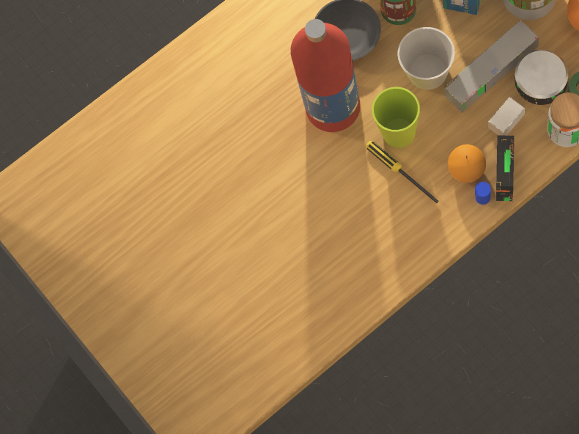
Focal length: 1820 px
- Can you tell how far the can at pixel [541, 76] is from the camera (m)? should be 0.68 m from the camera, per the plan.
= 2.89
